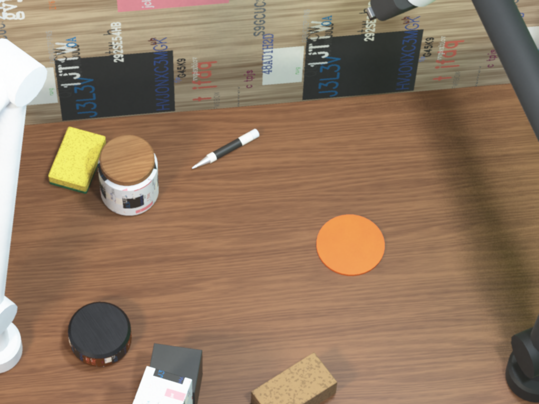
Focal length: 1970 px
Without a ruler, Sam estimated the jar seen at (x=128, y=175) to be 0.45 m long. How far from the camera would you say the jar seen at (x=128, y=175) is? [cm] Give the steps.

True size ≈ 11.5 cm
Edge pixels: (126, 134), (130, 214)
Apparent size = √((130 − 126)² + (214 − 134)²) = 80 px
Depth = focal length × true size ÷ apparent size = 1970 × 11.5 ÷ 80 = 283.2 cm
